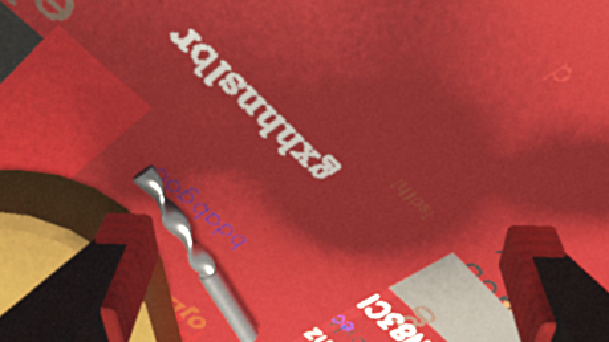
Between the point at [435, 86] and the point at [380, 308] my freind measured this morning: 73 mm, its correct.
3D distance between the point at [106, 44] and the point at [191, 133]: 28 mm
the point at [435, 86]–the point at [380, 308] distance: 73 mm
